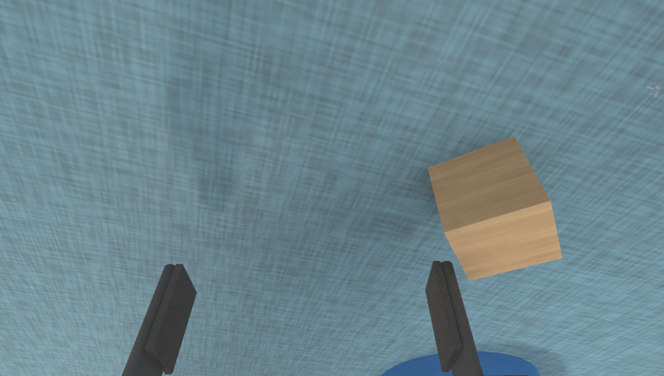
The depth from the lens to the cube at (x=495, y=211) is 98 millimetres.
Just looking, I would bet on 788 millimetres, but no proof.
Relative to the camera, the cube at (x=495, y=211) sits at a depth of 98 millimetres.
